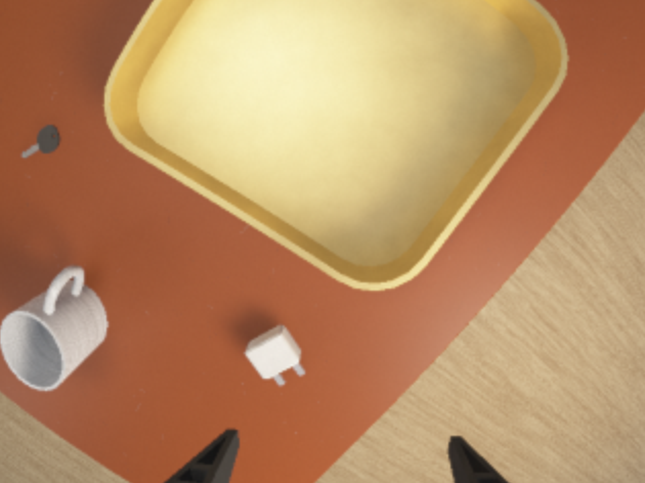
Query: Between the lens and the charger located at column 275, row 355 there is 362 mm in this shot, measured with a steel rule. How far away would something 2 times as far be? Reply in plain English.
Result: It works out to 724 mm.
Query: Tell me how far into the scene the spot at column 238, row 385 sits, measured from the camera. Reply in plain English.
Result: The distance from the camera to the spot at column 238, row 385 is 398 mm.
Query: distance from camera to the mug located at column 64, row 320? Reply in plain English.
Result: Along the camera's viewing axis, the mug located at column 64, row 320 is 324 mm out.
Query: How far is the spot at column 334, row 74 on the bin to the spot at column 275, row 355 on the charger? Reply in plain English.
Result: Measured point to point, the spot at column 334, row 74 on the bin and the spot at column 275, row 355 on the charger are 239 mm apart.
